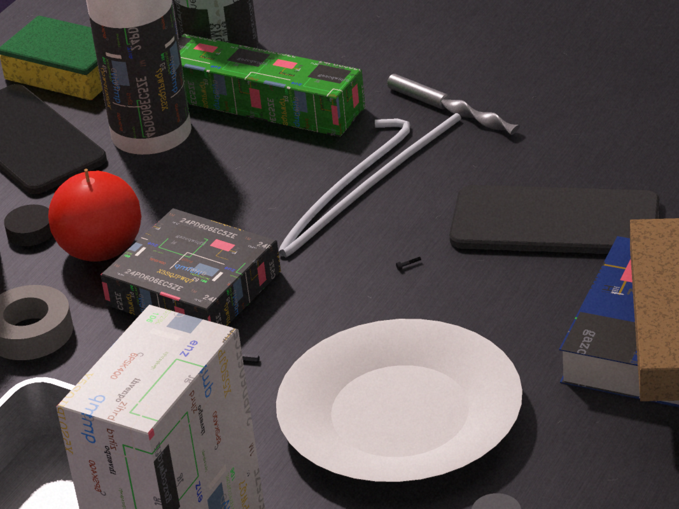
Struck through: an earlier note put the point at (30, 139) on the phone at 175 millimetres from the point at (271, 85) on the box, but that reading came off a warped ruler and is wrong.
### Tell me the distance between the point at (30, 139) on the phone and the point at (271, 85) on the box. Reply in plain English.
~197 millimetres

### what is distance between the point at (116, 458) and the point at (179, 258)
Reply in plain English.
Just about 353 millimetres.

